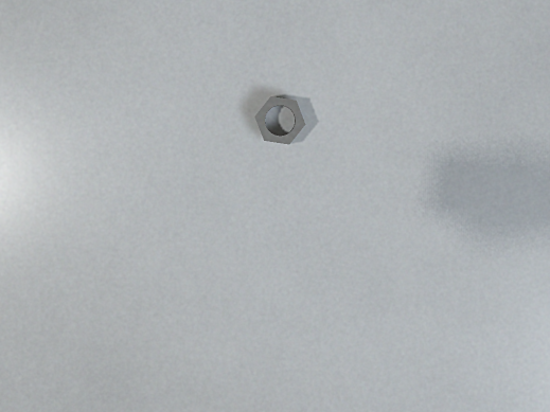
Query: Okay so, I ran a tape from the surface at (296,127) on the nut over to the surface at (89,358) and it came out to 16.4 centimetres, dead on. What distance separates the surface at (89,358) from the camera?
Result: 38.4 centimetres
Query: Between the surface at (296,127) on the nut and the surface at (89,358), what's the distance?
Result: 16.4 centimetres
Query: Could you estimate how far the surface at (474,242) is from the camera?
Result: 37.8 centimetres
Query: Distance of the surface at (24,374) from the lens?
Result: 38.5 centimetres
